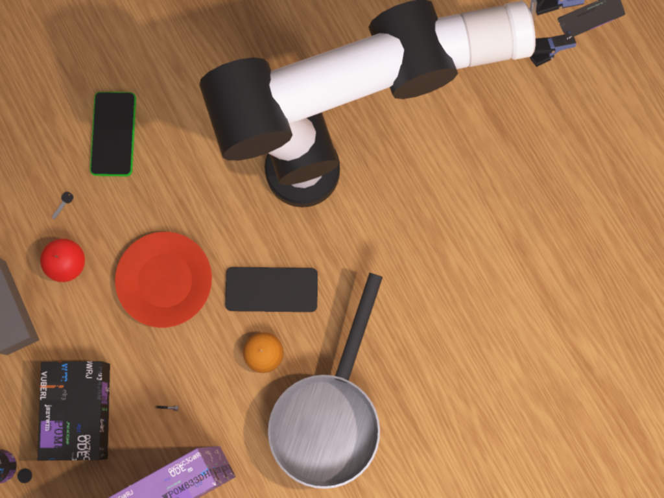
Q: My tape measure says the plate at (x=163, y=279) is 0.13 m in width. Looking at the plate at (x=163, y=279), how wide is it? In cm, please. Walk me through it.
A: Actual span ≈ 13.0 cm (from the question)
So the width is 13.0 cm.
